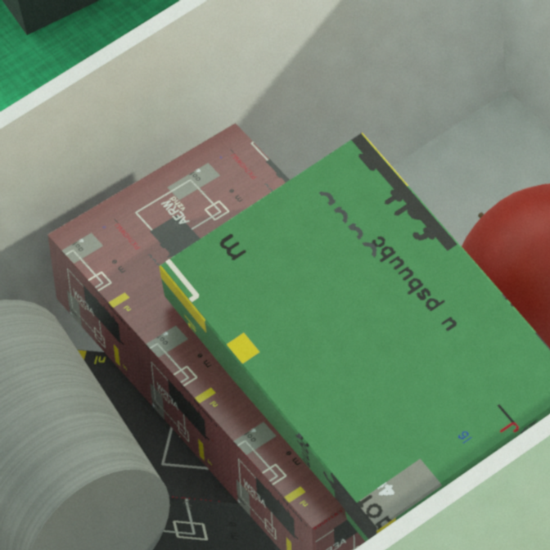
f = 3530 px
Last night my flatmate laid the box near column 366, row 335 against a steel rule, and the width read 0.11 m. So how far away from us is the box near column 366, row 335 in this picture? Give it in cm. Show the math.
Real span = 11.0 cm (your figure)
Endpoints: (264, 415), (465, 251)
Span in pixels = √((465 − 264)² + (415 − 251)²) = 259 px
Distance = focal length × real span / span in pixels = 3530 × 11.0 / 259 = 149.9 cm
